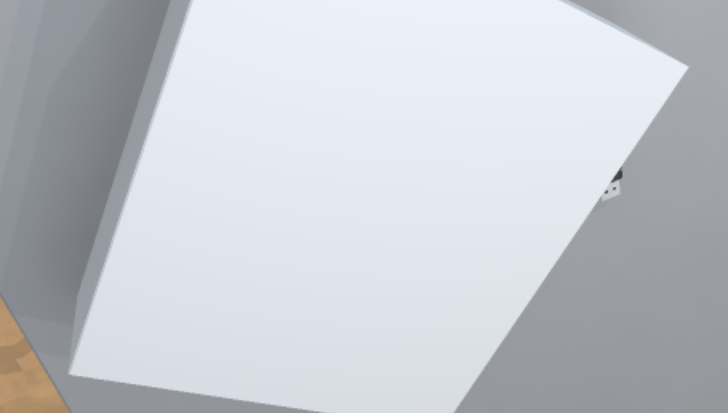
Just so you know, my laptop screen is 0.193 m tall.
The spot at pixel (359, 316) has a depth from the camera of 0.346 m.
